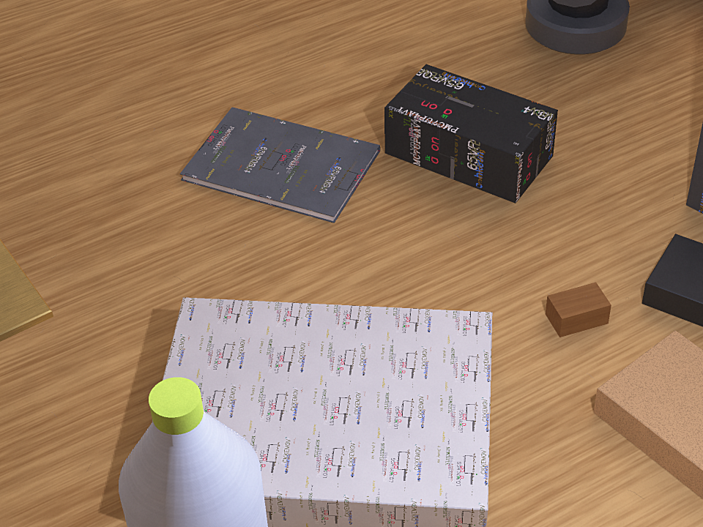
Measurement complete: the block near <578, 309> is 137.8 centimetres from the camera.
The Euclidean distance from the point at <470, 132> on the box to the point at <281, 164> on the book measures 22.8 centimetres.
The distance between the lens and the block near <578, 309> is 137.8 centimetres.
